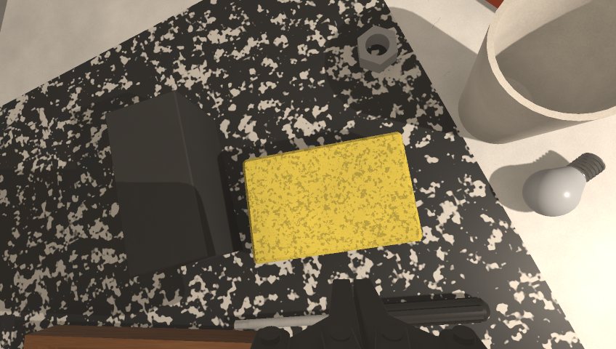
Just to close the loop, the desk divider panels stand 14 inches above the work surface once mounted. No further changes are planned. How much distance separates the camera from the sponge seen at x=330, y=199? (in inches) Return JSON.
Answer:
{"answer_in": 7.5}
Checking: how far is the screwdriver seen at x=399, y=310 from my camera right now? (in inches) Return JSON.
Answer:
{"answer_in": 7.8}
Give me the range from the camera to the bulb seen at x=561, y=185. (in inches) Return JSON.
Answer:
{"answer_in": 7.1}
